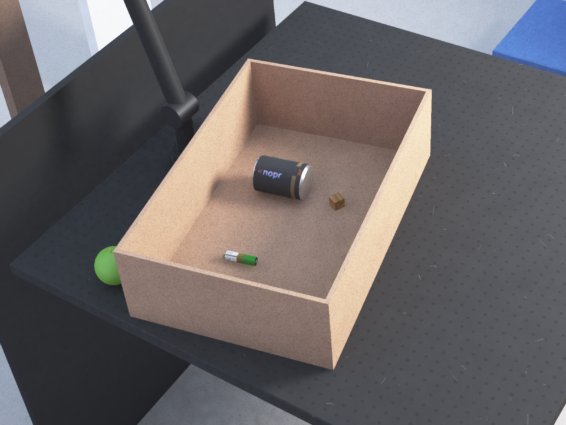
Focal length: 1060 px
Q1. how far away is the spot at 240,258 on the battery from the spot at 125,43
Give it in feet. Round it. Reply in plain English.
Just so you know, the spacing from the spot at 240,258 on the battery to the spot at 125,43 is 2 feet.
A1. The vector from the spot at 240,258 on the battery to the spot at 125,43 has a length of 2 feet.

